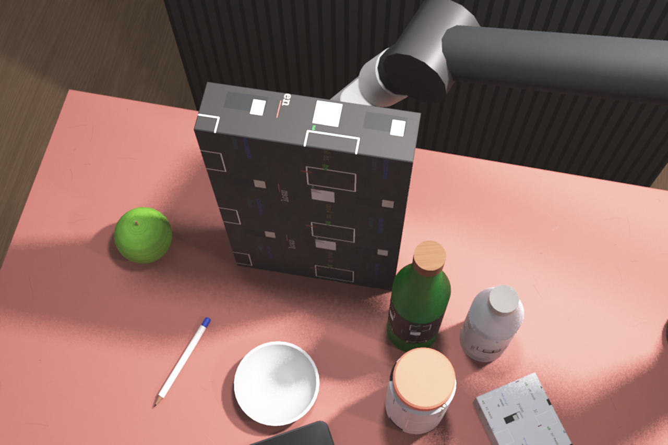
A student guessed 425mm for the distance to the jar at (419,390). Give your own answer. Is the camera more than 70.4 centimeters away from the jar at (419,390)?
Yes.

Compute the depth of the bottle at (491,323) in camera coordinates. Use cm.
Roughly 89.2 centimeters.

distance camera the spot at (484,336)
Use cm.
Its depth is about 91.1 centimeters.

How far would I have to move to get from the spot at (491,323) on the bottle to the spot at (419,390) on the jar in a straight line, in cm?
It's about 10.8 centimeters.

